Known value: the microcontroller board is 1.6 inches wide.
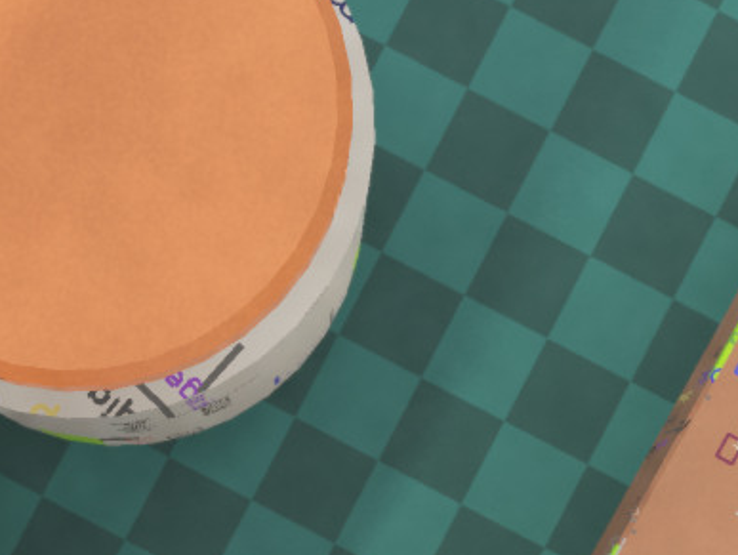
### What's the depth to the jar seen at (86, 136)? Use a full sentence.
The camera sees the jar seen at (86, 136) at a depth of 17 inches.

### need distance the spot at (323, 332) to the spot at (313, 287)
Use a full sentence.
The segment joining the spot at (323, 332) and the spot at (313, 287) has a length of 3 inches.

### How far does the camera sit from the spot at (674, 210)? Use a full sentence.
The spot at (674, 210) has a depth from the camera of 21 inches.

